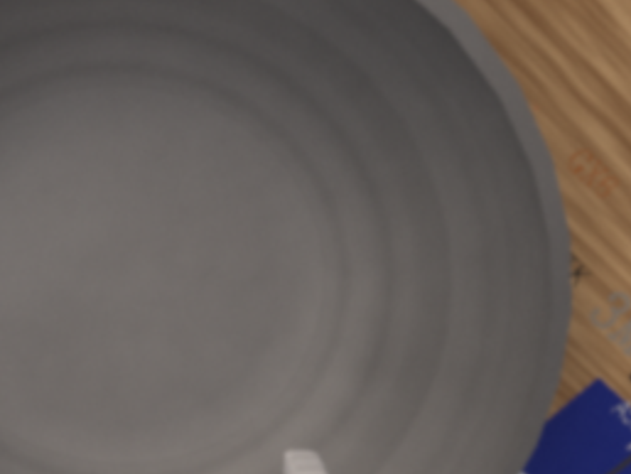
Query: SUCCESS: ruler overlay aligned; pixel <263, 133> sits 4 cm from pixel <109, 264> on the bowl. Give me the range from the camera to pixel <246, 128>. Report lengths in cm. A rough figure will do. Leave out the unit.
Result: 16
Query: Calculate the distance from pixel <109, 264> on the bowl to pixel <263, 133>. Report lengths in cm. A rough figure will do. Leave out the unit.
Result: 4
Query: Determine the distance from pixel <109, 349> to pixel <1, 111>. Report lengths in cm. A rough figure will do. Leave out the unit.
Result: 5
